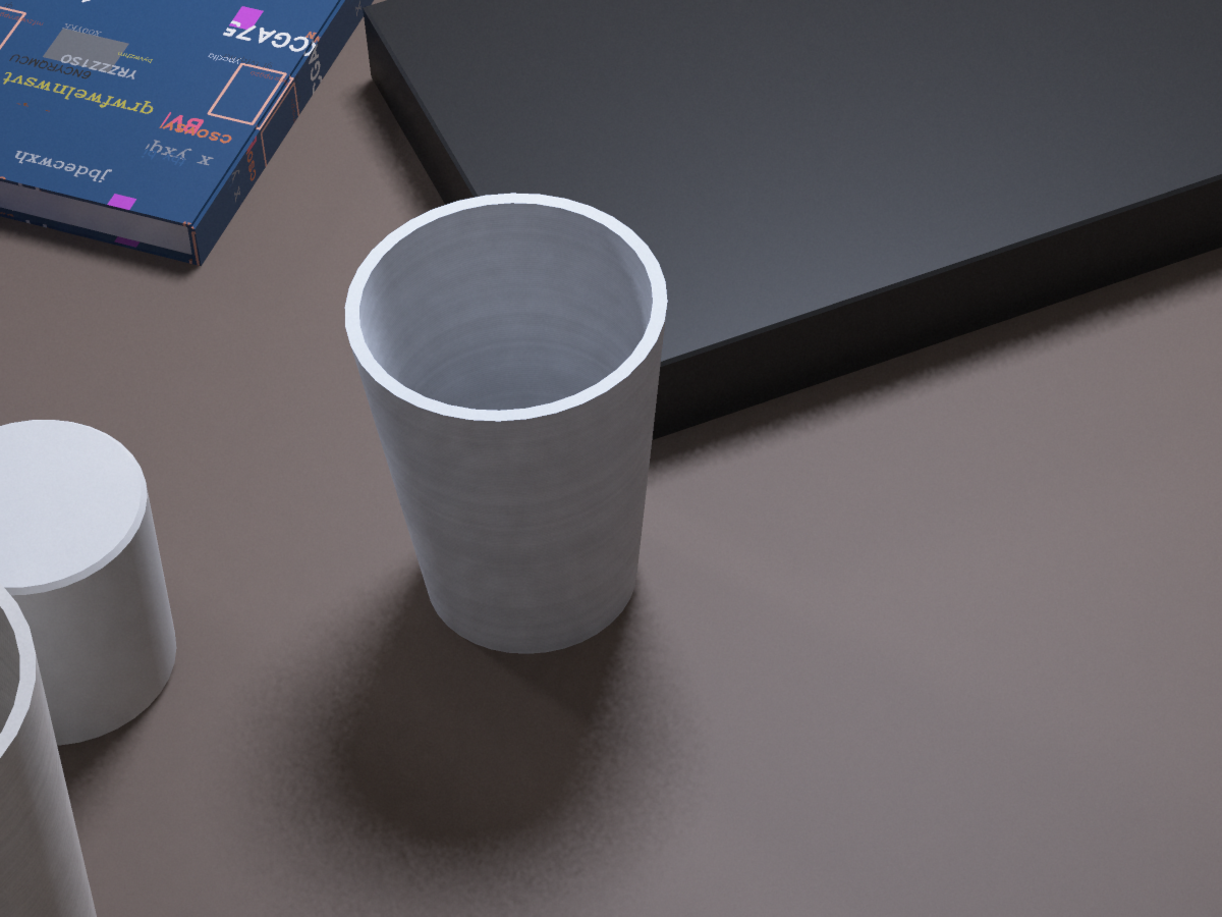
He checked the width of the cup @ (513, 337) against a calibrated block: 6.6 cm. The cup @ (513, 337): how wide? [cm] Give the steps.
Physical span ≈ 6.6 cm (given)
There's nothing to calculate: the width is 6.6 cm.
